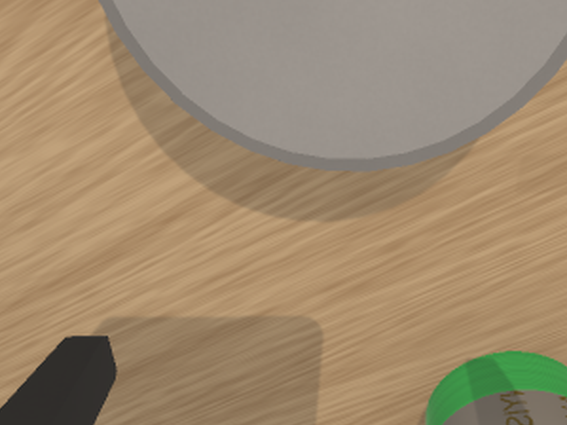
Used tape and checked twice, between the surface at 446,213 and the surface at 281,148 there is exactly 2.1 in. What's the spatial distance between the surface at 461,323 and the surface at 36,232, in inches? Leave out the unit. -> 4.1
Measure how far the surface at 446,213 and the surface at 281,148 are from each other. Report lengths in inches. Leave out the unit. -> 2.1
